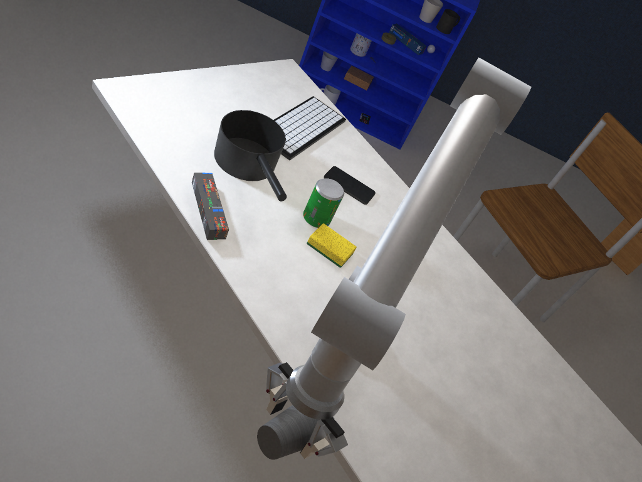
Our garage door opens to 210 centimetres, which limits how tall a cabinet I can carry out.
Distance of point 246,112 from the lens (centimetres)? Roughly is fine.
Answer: 161
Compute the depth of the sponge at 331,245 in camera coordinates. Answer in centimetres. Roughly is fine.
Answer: 148
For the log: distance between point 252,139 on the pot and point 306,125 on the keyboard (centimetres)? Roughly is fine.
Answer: 19
